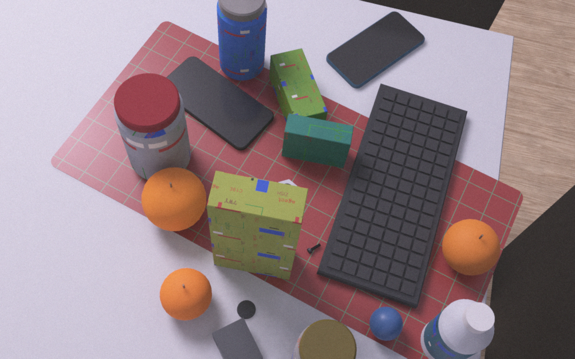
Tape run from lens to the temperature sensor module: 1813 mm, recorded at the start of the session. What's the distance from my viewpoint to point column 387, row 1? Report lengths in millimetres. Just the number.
1238
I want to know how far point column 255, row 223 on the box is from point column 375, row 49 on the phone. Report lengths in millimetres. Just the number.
421
